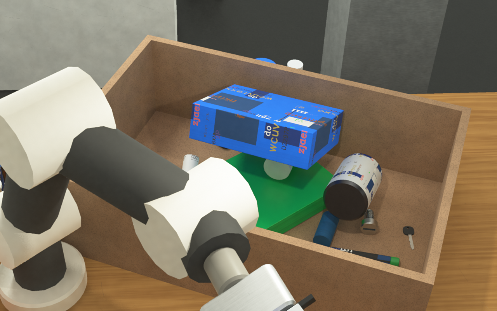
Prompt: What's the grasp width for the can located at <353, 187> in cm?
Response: 7.2

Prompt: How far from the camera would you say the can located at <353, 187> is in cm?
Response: 117.9

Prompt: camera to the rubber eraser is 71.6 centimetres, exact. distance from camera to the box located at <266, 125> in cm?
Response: 116.4

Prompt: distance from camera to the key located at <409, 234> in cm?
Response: 126.9

